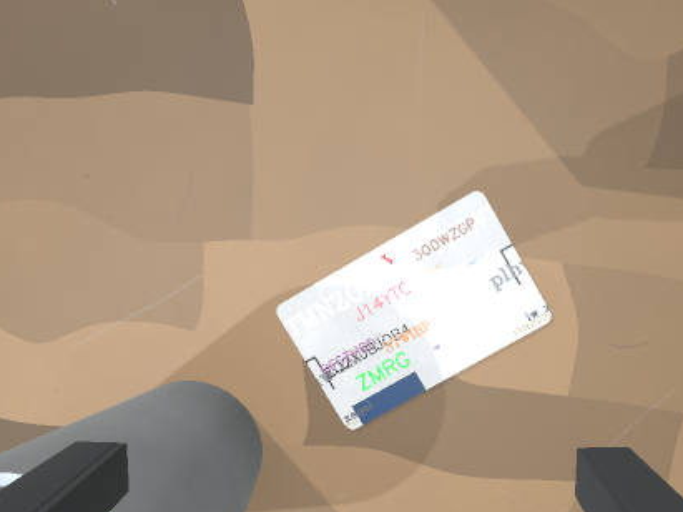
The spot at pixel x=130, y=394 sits 23.6 cm from the camera.
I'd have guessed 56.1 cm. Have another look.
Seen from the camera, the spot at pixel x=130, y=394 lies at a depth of 23.6 cm.
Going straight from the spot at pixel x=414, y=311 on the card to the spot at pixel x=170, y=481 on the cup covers 9.9 cm.
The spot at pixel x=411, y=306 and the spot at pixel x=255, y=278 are 5.8 cm apart.
